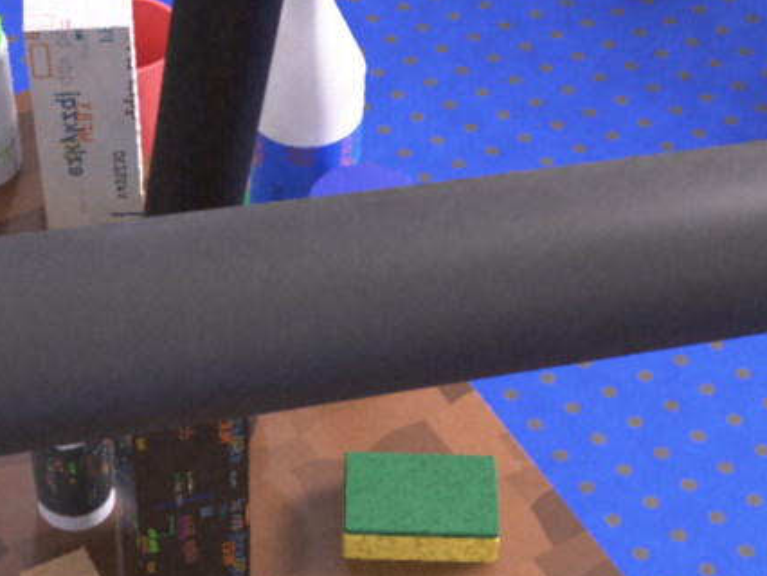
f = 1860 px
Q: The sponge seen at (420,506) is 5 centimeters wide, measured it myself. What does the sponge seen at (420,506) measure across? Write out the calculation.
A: Real span: about 5.0 cm (given)
So the width is 5.0 cm.
